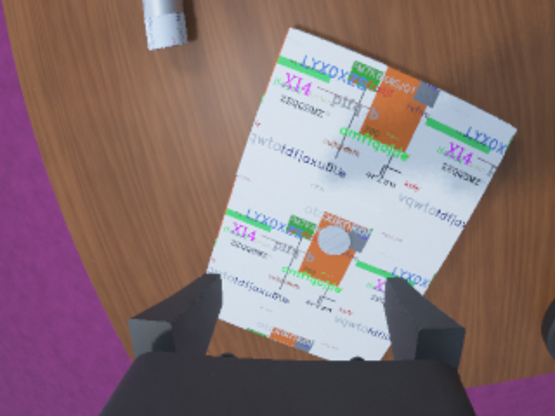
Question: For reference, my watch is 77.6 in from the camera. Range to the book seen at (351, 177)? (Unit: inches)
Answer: Approx. 10.6 in.

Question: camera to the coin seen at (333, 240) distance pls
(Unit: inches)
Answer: Approx. 11.3 in.

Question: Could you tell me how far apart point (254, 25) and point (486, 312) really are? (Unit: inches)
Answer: Approx. 10.9 in.

